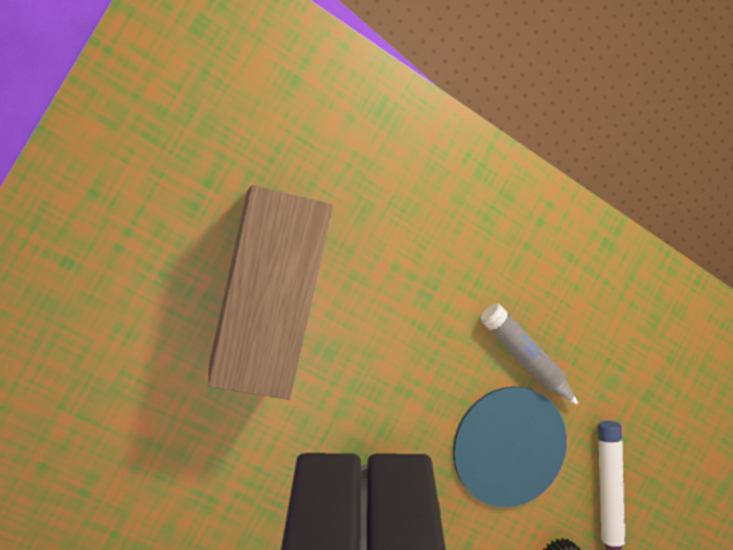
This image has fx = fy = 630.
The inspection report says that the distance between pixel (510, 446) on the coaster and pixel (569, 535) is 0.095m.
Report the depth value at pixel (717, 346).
About 0.511m
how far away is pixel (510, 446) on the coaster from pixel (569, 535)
0.095m
